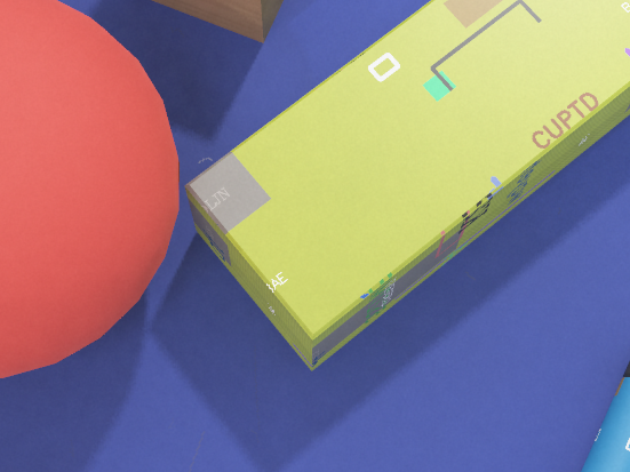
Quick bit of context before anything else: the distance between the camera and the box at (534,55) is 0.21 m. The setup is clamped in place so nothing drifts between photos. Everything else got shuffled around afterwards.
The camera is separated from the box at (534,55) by 0.21 m.
